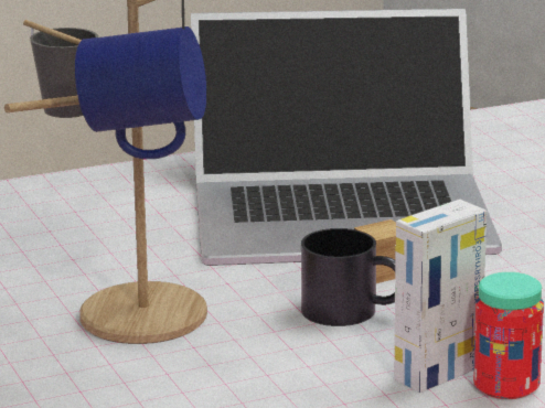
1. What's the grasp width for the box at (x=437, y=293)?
9 cm
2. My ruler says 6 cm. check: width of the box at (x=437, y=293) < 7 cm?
yep
